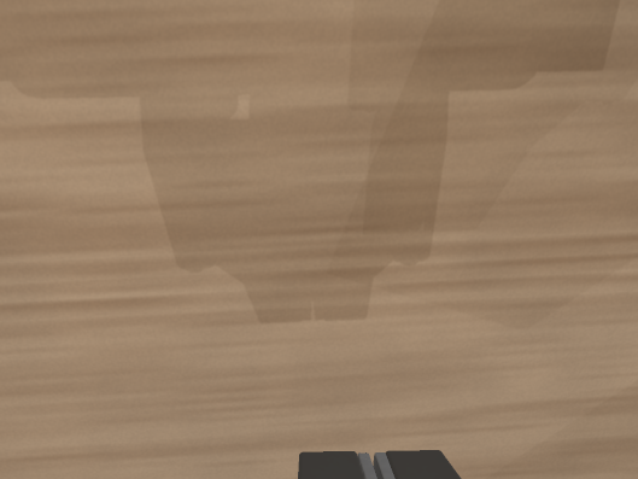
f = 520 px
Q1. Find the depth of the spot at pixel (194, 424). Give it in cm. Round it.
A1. 12 cm

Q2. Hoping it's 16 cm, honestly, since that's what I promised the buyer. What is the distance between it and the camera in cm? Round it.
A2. 12 cm

